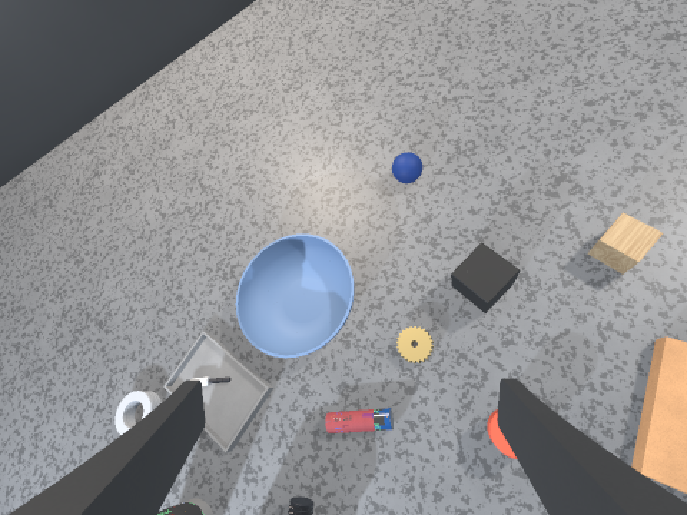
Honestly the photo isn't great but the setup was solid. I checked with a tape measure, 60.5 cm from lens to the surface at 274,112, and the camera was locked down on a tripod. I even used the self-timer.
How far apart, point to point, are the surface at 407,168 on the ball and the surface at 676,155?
29.3 cm
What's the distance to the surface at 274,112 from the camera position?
I'll go with the given 60.5 cm.
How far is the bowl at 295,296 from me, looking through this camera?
That's 46.5 cm.
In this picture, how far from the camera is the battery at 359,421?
The depth is 37.3 cm.
